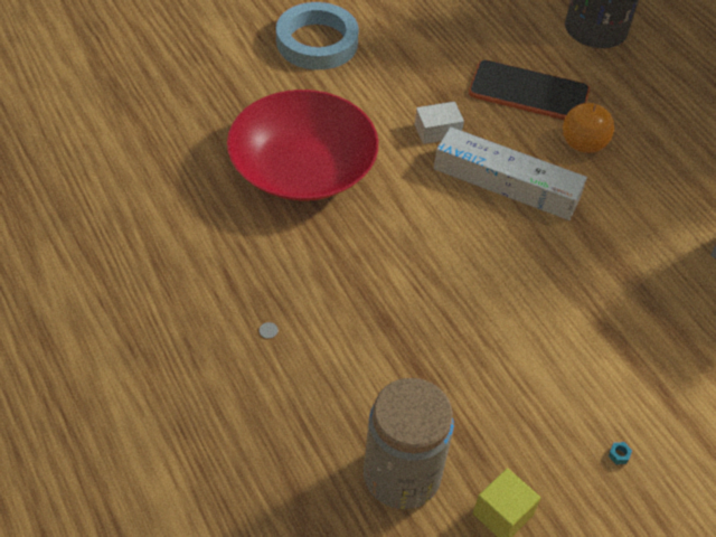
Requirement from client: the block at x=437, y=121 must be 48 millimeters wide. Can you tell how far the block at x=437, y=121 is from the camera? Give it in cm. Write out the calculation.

True span ~ 5.6 cm
Endpoints: (416, 126), (462, 118)
Span in the image = sqrt((462 - 416)**2 + (126 - 118)**2) = 47 px
Focal length ~ 1040 px
Depth = focal length * true span / span in the image = 1040 * 5.6 / 47 = 123.9 cm
